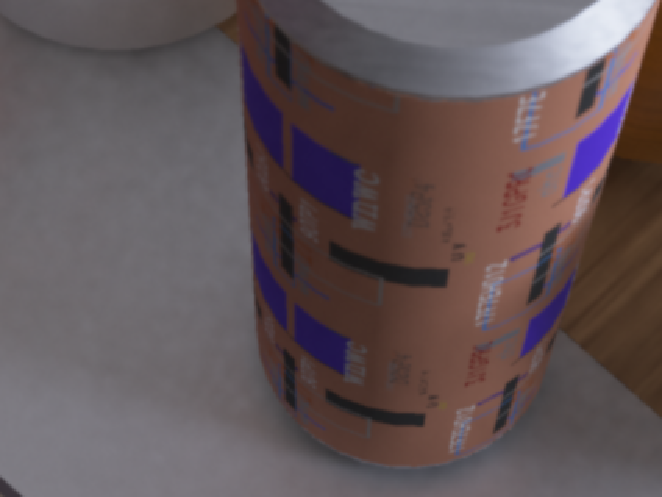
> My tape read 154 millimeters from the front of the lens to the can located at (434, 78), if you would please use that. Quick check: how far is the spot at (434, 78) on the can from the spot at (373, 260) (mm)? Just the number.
36
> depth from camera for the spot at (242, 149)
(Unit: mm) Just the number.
266
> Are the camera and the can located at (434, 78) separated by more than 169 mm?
no
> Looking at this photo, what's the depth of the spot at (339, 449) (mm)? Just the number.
240
